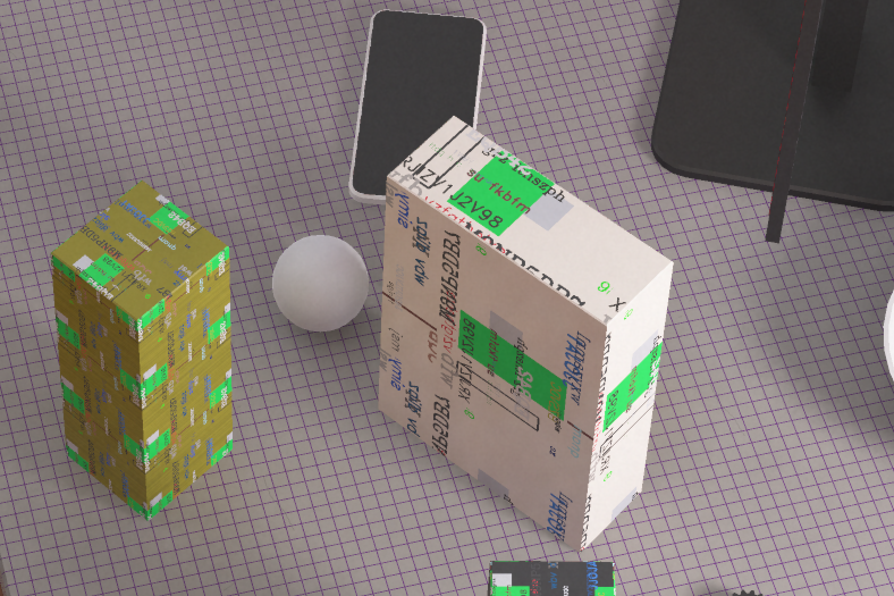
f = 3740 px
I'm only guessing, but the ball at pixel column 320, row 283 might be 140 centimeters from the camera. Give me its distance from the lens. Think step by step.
True size ≈ 5.6 cm
Edge pixels: (272, 283), (368, 283)
Apparent size = 368 - 272 = 96 px
Depth = focal length * true size / apparent size = 3740 * 5.6 / 96 = 218.2 cm
